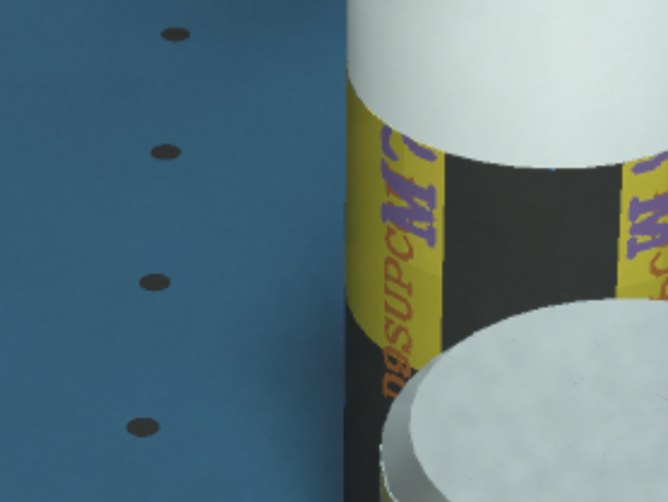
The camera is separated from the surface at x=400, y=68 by 24.6 in.
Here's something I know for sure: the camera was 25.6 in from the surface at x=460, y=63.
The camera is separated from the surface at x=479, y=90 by 25.6 in.
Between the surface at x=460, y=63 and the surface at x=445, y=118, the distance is 0.4 in.
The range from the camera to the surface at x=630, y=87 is 25.6 in.
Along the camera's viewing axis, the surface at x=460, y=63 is 25.6 in out.
